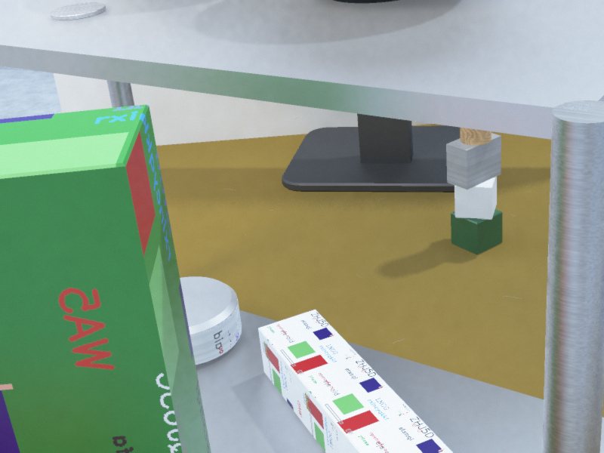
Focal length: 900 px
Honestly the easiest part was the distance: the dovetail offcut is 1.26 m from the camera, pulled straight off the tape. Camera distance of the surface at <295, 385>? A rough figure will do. The camera is 0.6 m from the surface at <295, 385>.
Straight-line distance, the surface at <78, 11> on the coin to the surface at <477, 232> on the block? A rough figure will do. About 0.48 m.
